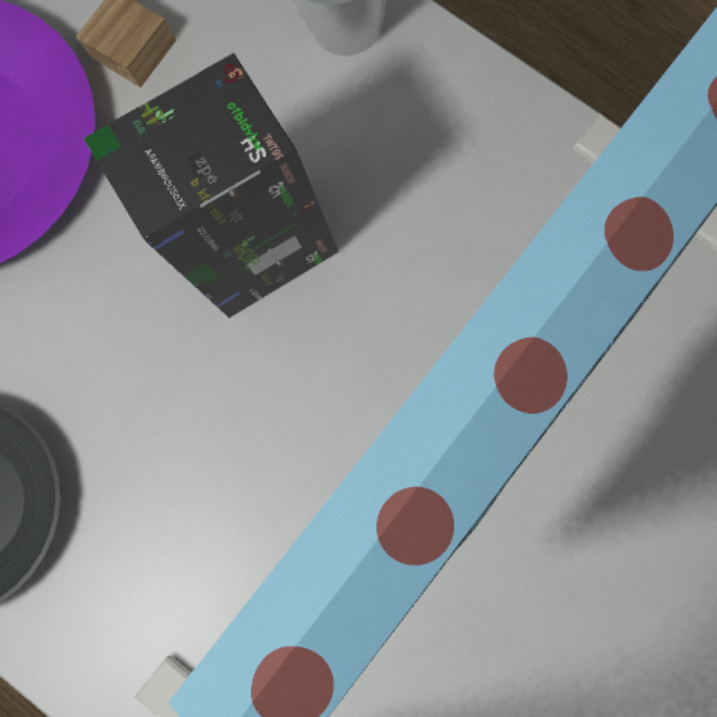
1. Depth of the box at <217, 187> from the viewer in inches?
About 16.8 in
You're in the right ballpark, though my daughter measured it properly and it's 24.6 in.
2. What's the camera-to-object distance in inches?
24.6 in
